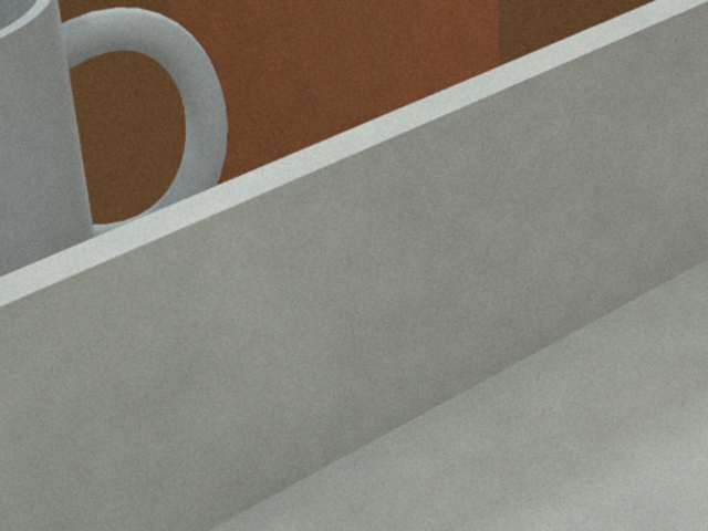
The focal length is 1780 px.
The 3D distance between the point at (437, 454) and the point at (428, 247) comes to 2 inches.
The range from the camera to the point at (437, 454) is 15 inches.
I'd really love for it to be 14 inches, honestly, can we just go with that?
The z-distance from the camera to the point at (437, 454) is 15 inches.
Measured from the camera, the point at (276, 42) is 63 inches away.
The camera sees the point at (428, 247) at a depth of 15 inches.
